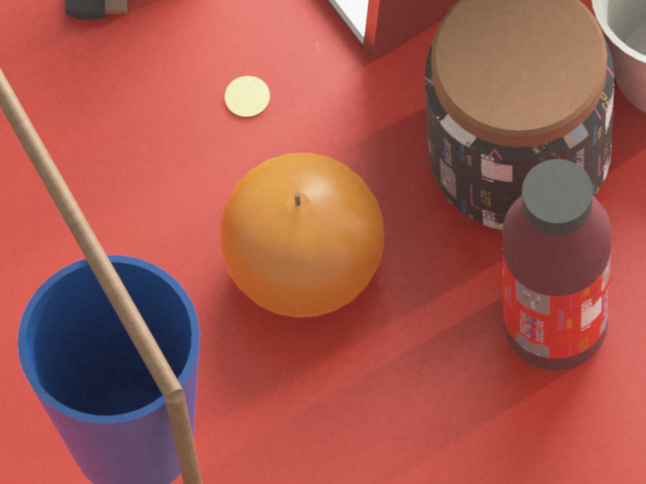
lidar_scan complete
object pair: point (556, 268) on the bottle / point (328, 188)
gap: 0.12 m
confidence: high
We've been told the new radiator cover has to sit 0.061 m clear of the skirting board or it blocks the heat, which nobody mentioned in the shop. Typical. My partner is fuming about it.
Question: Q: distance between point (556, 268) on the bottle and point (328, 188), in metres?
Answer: 0.12

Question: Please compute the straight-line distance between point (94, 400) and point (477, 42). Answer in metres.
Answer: 0.3

